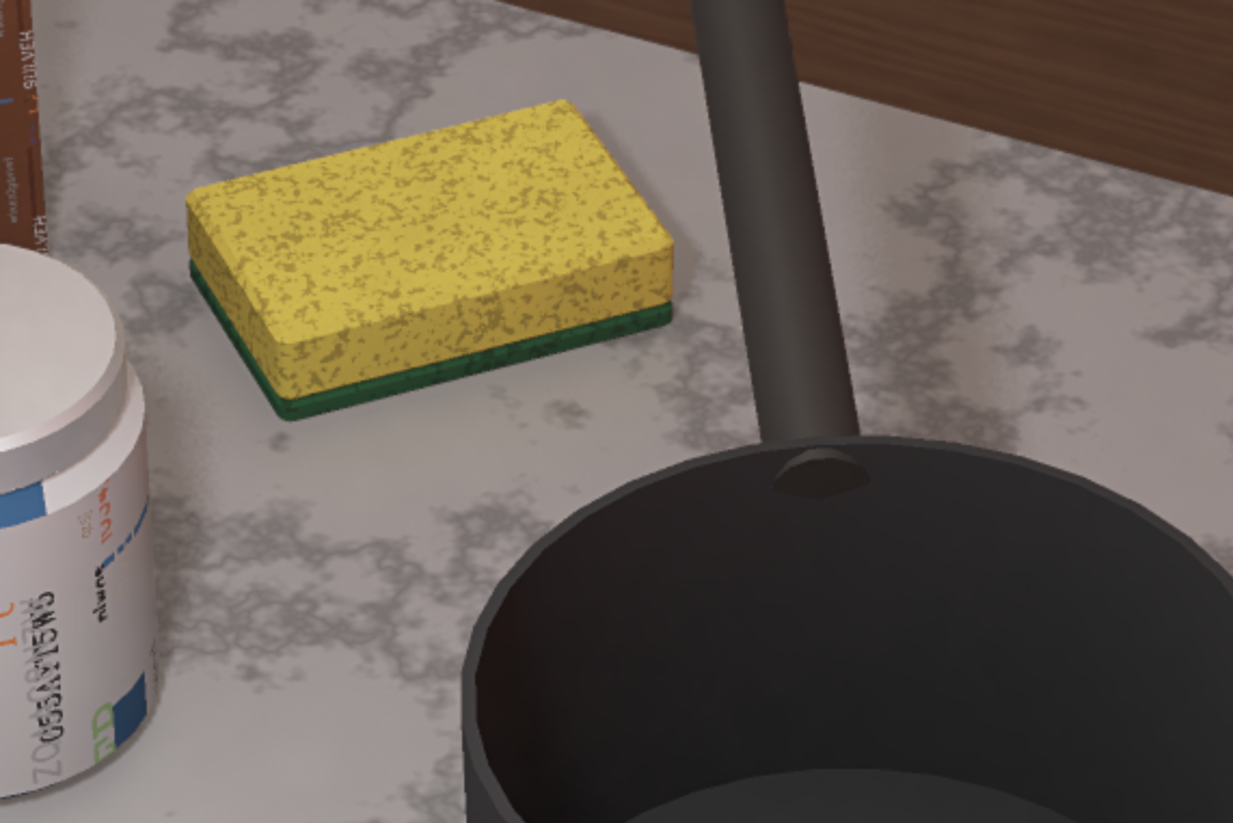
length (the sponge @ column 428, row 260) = 0.11 meters
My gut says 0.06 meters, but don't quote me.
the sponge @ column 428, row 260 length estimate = 0.11 meters
